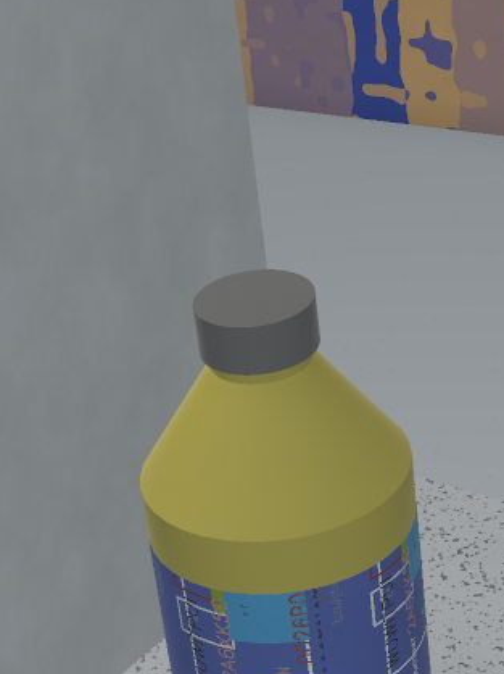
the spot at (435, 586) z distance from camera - 66.1 cm
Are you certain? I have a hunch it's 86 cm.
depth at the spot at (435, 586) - 66.1 cm
